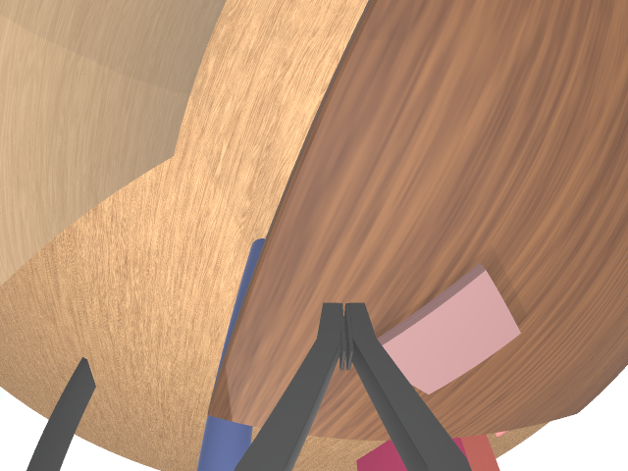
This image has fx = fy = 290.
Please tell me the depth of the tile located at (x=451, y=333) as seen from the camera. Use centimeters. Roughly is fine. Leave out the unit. 19
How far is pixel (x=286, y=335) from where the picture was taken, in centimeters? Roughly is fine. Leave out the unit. 20
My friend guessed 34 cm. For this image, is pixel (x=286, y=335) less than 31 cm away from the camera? Yes.
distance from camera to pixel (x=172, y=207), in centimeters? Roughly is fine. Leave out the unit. 95
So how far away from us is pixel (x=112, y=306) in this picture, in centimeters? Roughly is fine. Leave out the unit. 117
